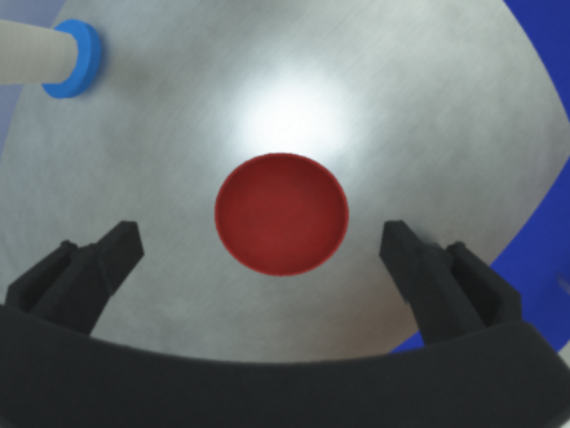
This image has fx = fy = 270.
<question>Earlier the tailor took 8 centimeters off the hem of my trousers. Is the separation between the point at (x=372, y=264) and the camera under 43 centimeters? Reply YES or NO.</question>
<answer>YES</answer>
